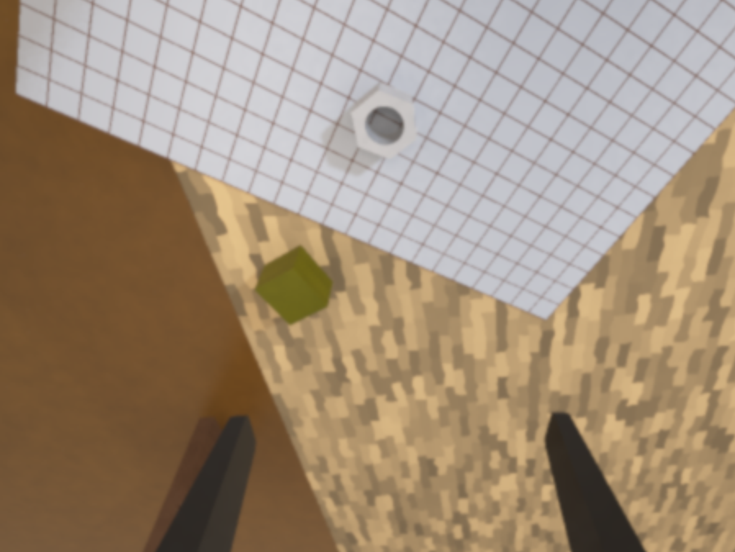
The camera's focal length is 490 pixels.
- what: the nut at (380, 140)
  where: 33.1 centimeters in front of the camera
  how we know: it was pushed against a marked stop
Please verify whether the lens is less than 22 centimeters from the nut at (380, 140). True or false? false
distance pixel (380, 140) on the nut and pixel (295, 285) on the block around 13 centimeters
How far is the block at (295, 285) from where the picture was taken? around 38.3 centimeters
